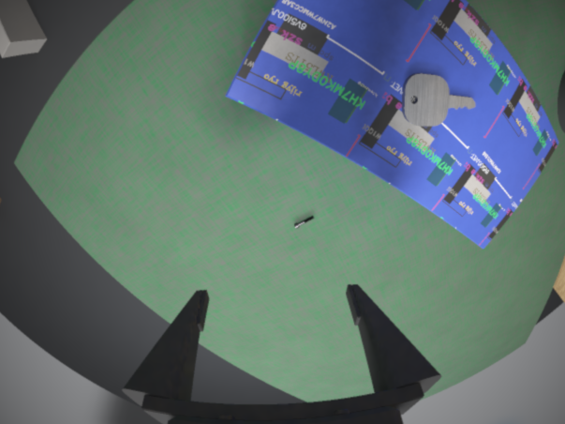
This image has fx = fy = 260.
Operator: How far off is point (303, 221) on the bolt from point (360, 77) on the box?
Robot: 13.3 cm
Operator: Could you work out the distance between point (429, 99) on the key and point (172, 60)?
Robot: 15.8 cm
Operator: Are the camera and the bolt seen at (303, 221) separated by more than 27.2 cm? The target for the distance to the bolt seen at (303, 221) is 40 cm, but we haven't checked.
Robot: no
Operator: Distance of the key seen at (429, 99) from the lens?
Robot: 10.3 cm
